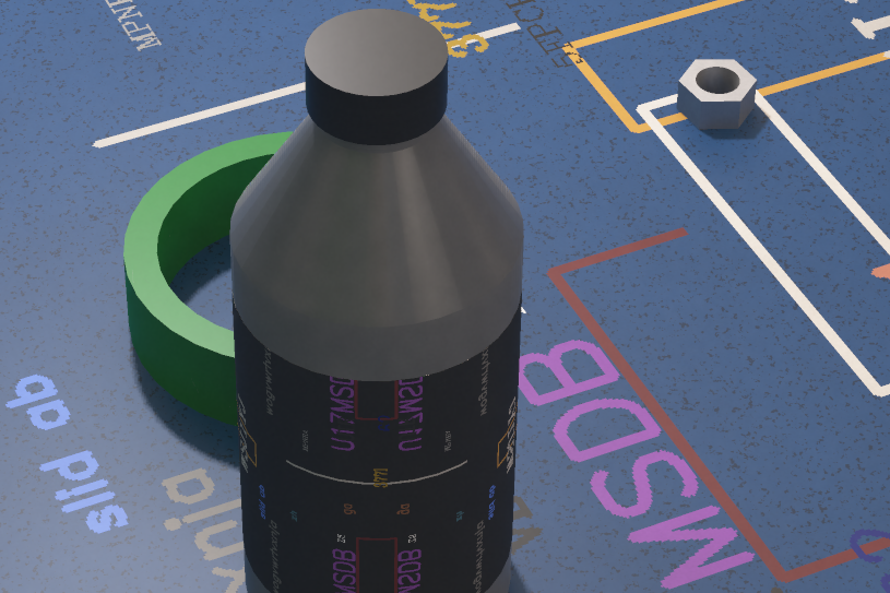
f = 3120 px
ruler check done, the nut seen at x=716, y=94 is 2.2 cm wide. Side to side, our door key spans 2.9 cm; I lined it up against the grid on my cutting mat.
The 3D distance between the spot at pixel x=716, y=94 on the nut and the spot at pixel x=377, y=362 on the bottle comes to 24.8 cm.
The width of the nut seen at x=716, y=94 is 2.2 cm.
